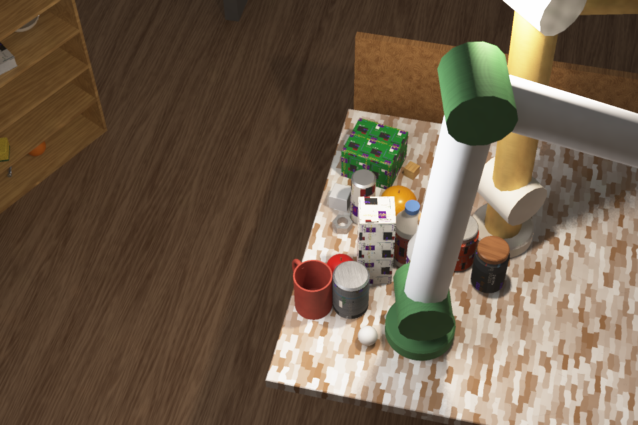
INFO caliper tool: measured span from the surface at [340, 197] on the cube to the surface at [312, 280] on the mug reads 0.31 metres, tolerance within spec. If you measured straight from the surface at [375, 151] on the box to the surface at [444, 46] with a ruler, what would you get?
0.48 metres
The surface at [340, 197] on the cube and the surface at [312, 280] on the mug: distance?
According to the information above, 0.31 metres.
